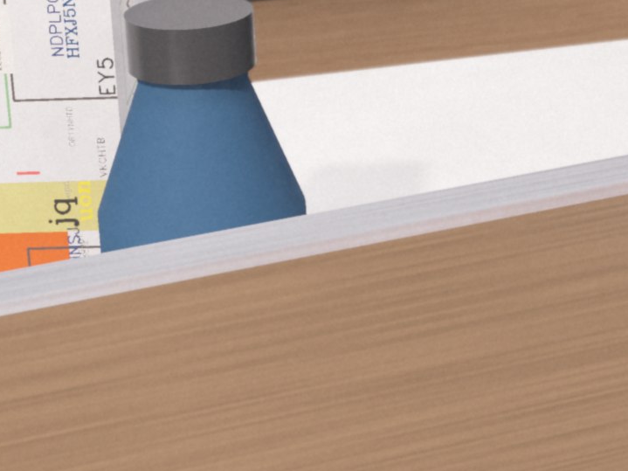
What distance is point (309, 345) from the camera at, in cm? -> 27.4
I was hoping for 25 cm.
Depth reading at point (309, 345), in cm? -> 27.4
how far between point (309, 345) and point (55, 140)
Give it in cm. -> 35.2
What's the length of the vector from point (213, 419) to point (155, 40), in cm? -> 30.2
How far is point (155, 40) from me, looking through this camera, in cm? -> 56.8
